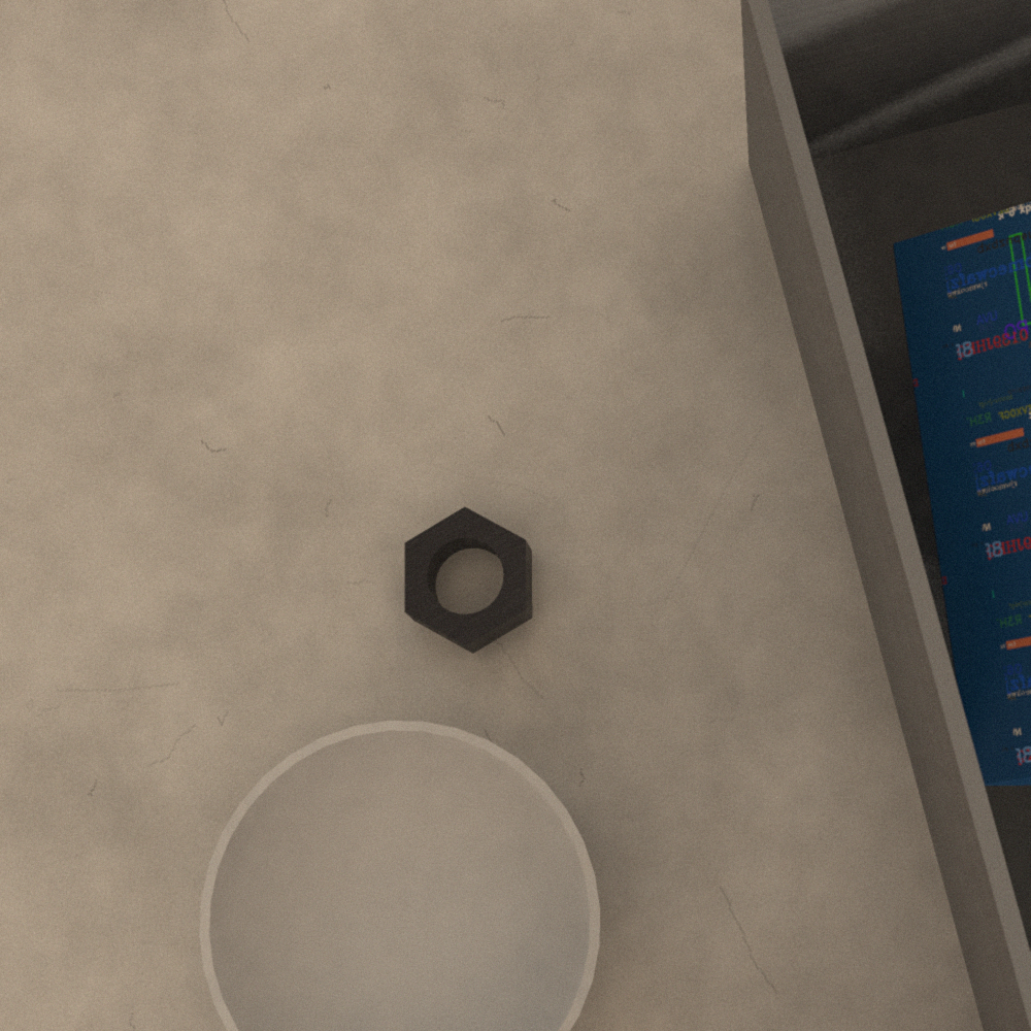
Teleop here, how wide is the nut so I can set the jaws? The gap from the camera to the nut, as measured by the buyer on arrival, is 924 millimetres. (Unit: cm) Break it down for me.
Distance from the camera = 92.4 cm (your figure)
Edge pixels: (409, 615), (528, 544)
Apparent size = √((528 - 409)² + (615 - 544)²) = 139 px
Focal length ≈ 2610 px
True size = distance from the camera × apparent size / focal length = 92.4 × 139 / 2610 = 4.9 cm
